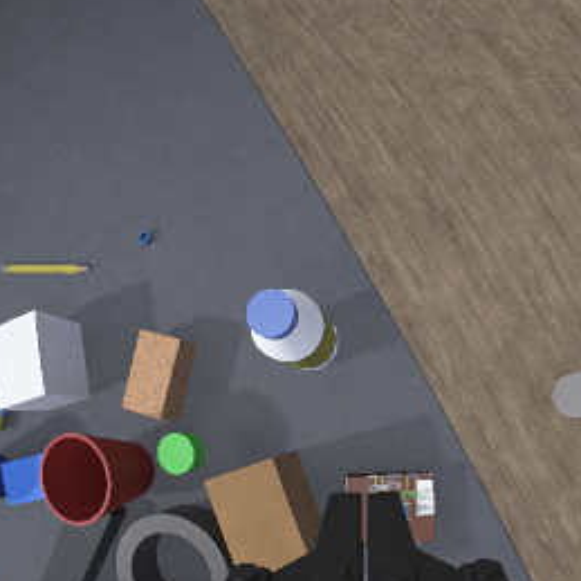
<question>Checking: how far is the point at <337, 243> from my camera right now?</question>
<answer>44.7 centimetres</answer>
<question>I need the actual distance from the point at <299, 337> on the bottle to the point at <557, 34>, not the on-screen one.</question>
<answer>127.6 centimetres</answer>
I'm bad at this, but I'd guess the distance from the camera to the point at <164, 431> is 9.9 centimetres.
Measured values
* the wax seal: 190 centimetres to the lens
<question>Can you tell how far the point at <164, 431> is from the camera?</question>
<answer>44.4 centimetres</answer>
